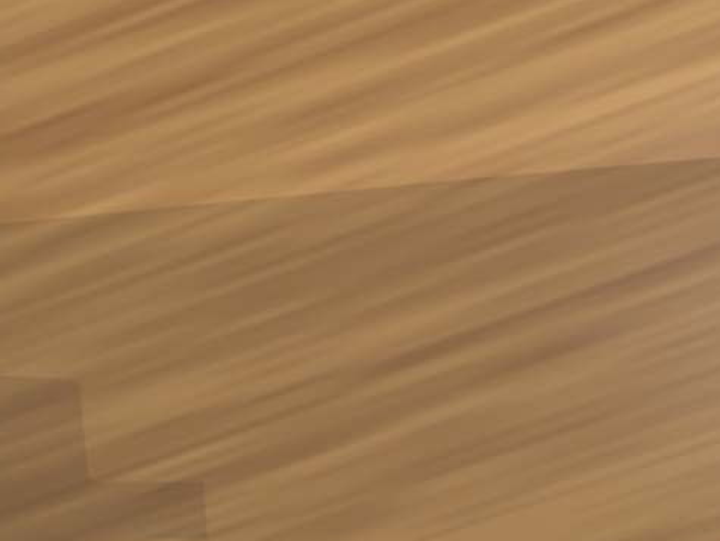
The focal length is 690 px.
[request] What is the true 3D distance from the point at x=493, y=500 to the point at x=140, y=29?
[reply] 11.1 cm.
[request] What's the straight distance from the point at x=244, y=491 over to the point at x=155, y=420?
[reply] 2.2 cm.
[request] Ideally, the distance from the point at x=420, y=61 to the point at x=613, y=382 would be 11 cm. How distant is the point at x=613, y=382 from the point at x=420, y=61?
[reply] 7 cm.
